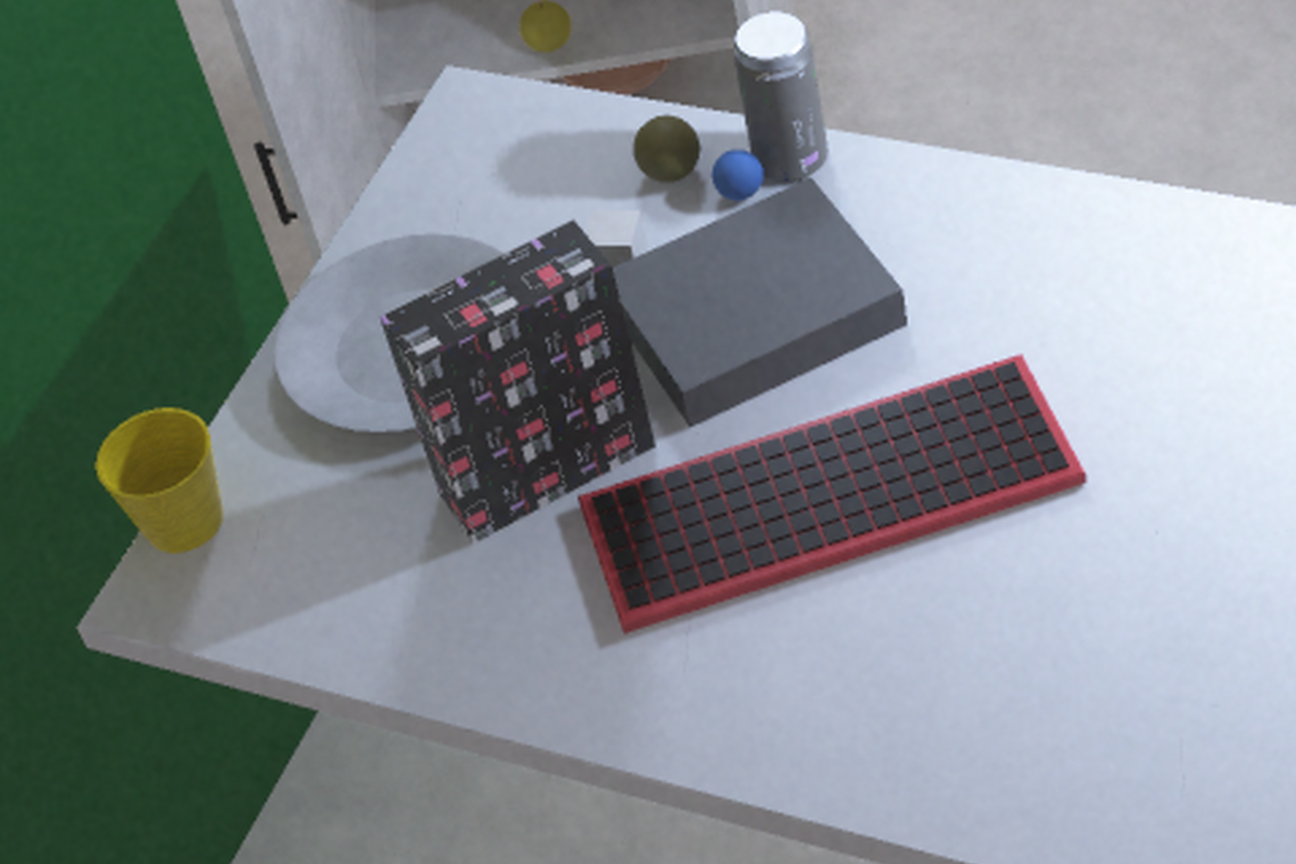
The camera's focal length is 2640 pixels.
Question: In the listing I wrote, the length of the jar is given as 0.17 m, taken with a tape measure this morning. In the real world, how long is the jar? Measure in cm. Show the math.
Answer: True span = 17.0 cm (as stated)
Answer: 17.0 cm
